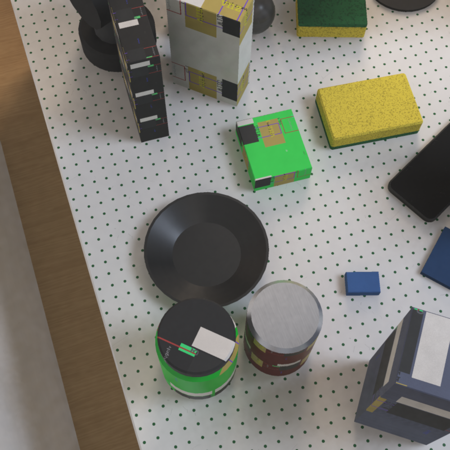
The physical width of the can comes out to 2.8 inches.
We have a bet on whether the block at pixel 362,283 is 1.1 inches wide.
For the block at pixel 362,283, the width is 1 inch.
